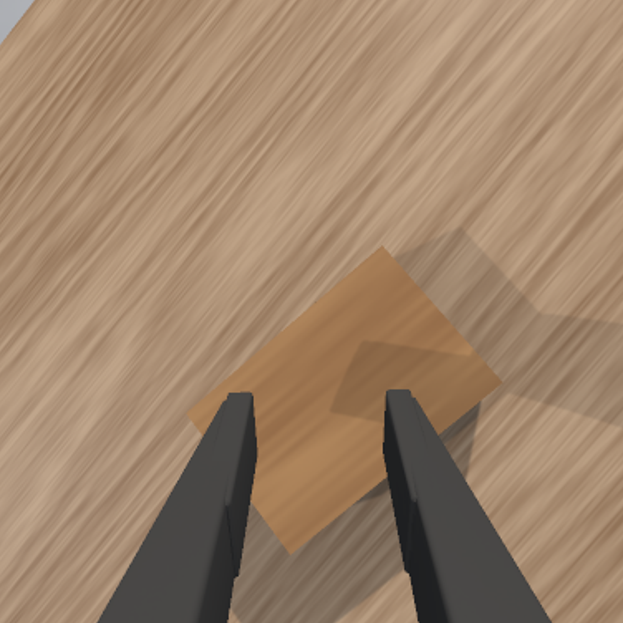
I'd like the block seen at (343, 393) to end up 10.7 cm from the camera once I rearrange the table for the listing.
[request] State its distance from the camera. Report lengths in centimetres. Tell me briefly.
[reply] Seen from the camera, the block seen at (343, 393) lies at a depth of 14.7 cm.
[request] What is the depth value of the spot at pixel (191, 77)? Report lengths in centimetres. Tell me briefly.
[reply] The z-distance from the camera to the spot at pixel (191, 77) is 19.7 cm.
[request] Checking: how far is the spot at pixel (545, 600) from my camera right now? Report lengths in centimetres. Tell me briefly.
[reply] The spot at pixel (545, 600) sits 16 cm from the camera.
